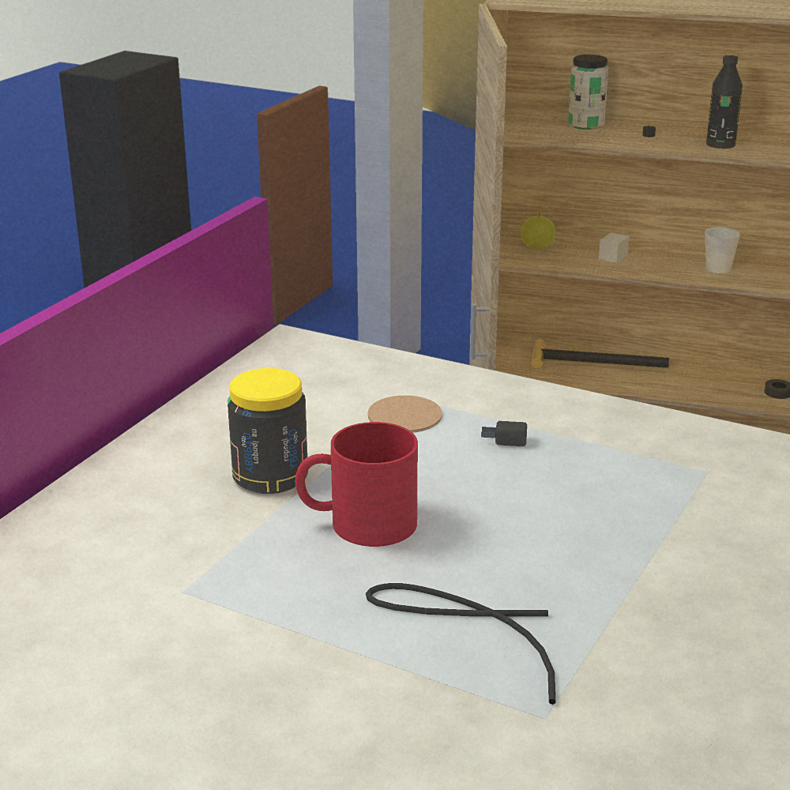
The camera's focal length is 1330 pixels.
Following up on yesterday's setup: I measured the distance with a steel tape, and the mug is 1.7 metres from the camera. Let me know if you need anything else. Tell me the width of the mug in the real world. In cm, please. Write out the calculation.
Distance from the camera ≈ 170.0 cm (from the question)
Opposite edges: (295, 484), (417, 484)
Span in the image = 417 - 295 = 122 px
True span = distance from the camera · span in the image / focal length = 170.0 · 122 / 1330 = 15.6 cm
